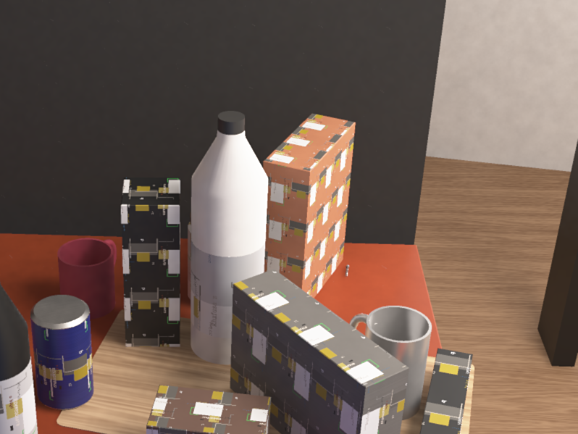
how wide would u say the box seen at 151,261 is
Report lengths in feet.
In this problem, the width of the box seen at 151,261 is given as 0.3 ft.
0.3 ft.
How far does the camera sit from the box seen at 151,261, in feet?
About 5.8 ft.
